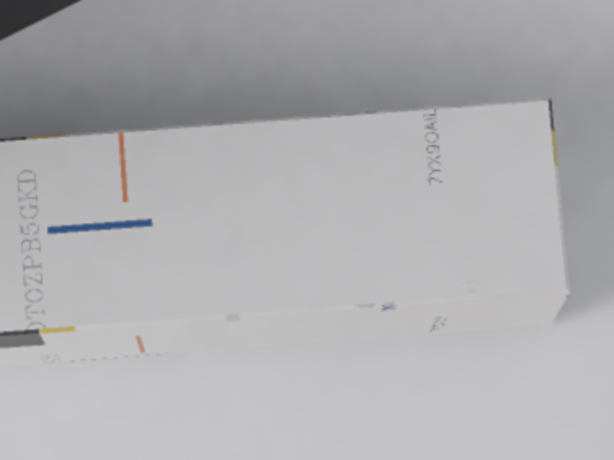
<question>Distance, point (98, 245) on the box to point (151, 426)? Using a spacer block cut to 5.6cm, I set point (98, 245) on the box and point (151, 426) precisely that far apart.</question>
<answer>5.6cm</answer>
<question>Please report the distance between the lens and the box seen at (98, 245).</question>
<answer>58.2cm</answer>
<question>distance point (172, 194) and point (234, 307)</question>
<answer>2.7cm</answer>
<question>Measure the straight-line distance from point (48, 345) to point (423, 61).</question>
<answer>11.1cm</answer>
